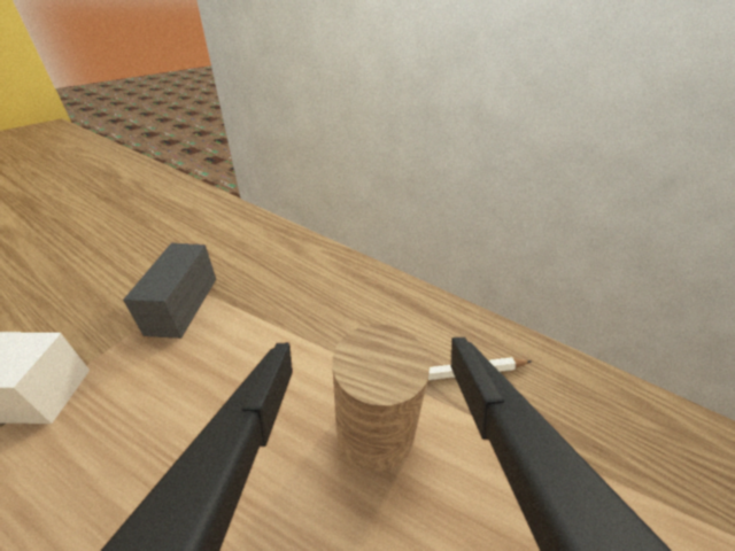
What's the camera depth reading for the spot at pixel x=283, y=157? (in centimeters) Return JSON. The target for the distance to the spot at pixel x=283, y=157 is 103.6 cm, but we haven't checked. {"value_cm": 91.1}
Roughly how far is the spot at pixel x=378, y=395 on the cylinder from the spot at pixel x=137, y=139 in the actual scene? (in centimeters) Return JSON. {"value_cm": 286.8}
